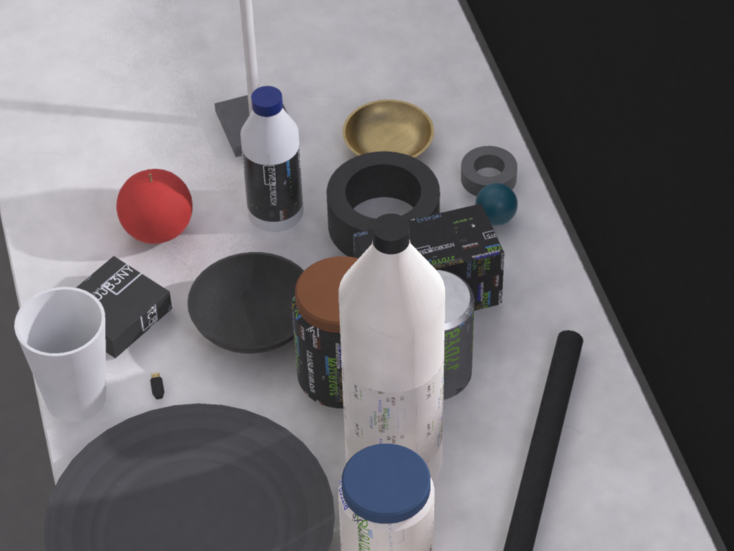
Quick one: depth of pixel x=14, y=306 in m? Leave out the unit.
2.83
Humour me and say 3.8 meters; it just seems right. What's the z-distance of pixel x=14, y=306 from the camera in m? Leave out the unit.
2.83
